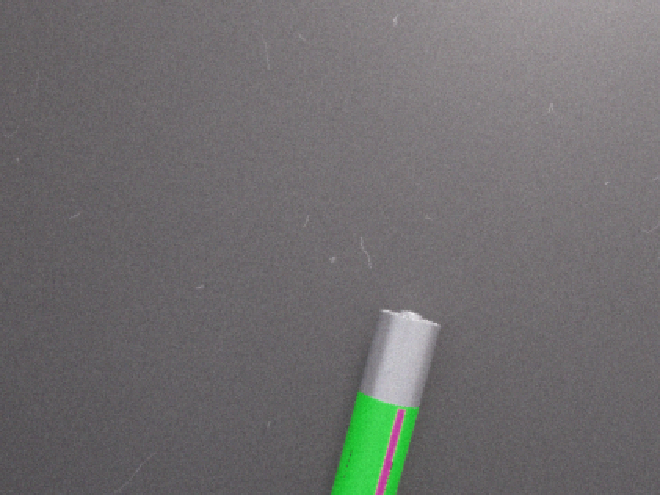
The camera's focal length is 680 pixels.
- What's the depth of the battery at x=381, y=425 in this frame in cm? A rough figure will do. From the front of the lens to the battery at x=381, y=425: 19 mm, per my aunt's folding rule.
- That 19 mm doesn't fit this picture. I'd estimate 19 cm.
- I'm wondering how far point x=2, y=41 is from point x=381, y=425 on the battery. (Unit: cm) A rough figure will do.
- Close to 18 cm.
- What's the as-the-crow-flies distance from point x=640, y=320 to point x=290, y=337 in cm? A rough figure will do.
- The distance is about 10 cm.
